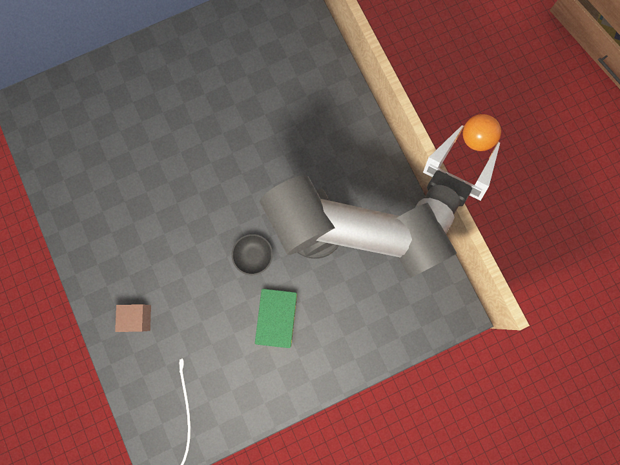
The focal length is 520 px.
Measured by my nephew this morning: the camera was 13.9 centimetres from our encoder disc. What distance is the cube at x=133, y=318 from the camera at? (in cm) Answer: 102.1 centimetres.
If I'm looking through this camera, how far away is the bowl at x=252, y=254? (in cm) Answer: 108.9 centimetres.
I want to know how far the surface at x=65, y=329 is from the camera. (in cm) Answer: 183 centimetres.
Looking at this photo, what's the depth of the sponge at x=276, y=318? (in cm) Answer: 104.3 centimetres.
